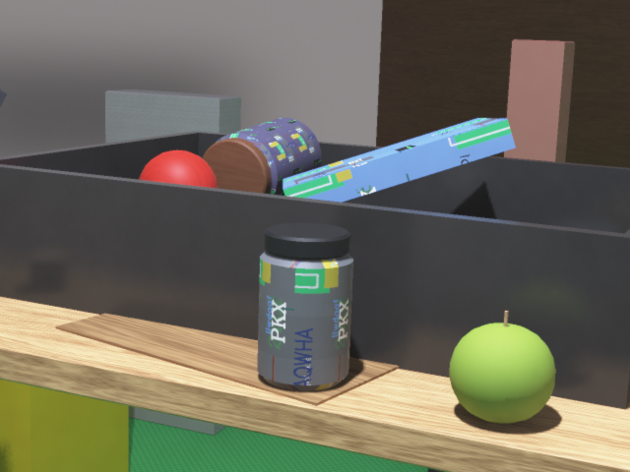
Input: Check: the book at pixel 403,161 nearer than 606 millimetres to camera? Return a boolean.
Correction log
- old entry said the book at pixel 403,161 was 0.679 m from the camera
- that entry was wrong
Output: False
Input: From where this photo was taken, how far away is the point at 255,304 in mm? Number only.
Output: 820
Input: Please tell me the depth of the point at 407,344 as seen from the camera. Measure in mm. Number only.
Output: 769
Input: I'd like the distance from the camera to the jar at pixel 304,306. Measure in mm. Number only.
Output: 696
